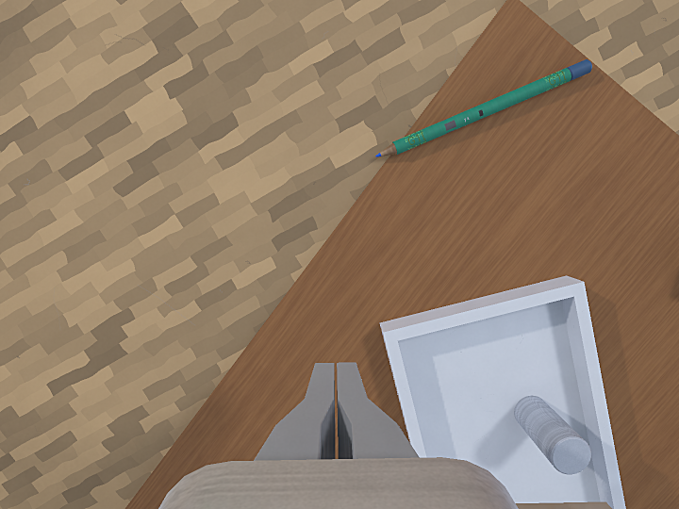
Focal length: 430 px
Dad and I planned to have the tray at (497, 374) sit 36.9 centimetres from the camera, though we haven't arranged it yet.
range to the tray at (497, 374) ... 29.6 centimetres
